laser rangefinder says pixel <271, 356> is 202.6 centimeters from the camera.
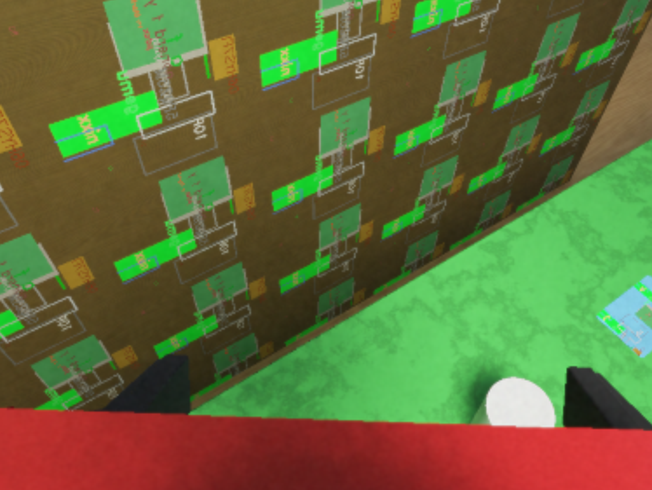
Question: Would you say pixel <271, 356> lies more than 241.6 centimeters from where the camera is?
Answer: no

